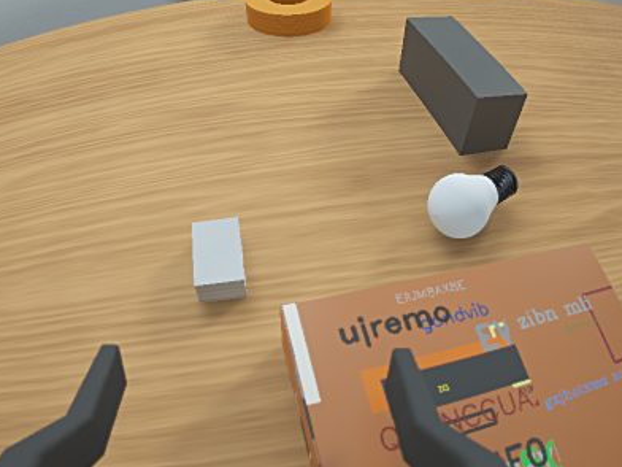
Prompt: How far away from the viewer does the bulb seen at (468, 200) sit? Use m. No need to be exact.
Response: approximately 0.21 m

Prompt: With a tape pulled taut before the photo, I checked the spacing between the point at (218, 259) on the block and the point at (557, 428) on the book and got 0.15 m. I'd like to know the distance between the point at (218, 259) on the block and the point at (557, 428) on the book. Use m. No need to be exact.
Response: 0.15 m

